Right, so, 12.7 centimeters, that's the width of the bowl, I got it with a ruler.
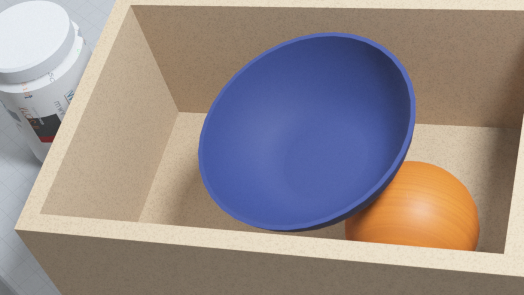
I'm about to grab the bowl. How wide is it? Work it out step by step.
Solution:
True size = 12.7 cm (as stated)
There's nothing to calculate: the width is 12.7 cm.
